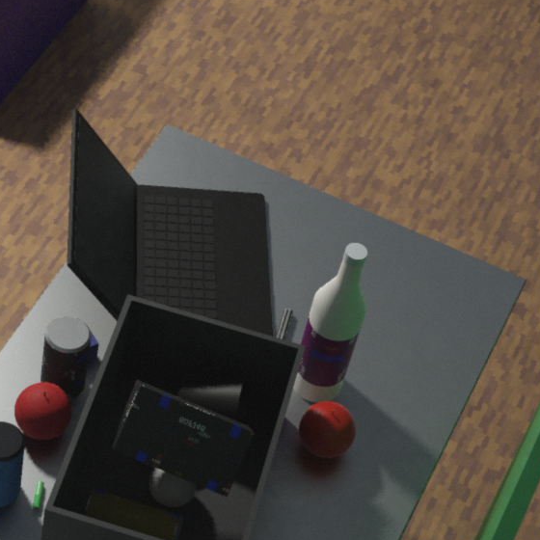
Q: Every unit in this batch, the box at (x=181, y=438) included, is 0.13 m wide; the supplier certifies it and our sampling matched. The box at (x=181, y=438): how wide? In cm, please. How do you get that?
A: Physical size ≈ 13.0 cm (as stated)
There's nothing to calculate: the width is 13.0 cm.
